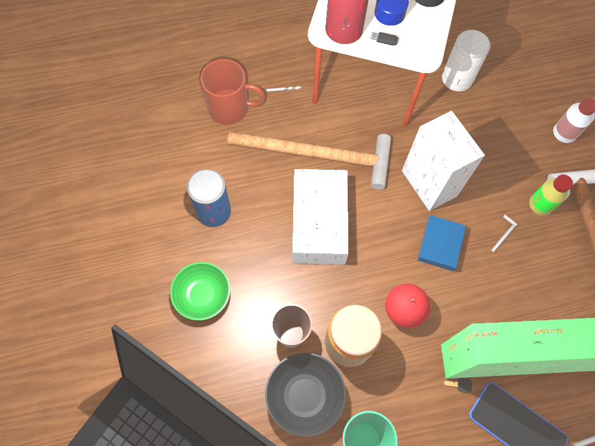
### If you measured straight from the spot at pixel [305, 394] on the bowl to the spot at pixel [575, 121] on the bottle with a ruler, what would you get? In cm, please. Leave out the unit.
72.6

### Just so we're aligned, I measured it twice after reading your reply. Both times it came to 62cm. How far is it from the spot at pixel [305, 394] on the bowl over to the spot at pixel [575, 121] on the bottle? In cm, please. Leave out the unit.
62

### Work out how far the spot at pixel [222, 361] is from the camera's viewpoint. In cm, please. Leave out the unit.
87.7

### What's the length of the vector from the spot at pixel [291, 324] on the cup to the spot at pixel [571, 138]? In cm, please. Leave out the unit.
57.4

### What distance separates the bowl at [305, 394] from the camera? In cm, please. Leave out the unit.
85.8

